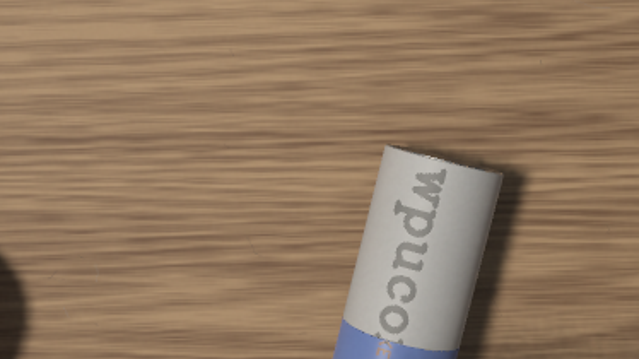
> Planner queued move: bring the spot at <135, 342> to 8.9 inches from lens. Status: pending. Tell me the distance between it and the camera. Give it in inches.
9.1 inches.
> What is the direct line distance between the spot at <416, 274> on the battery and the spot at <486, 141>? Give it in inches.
1.6 inches.
